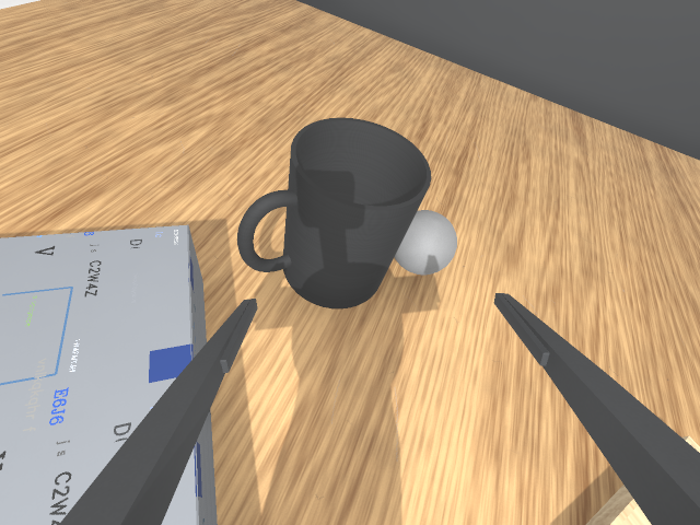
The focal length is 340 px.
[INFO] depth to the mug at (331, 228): 7.8 inches
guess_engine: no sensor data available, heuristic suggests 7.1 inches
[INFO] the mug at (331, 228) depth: 7.8 inches
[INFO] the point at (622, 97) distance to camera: 22.8 inches
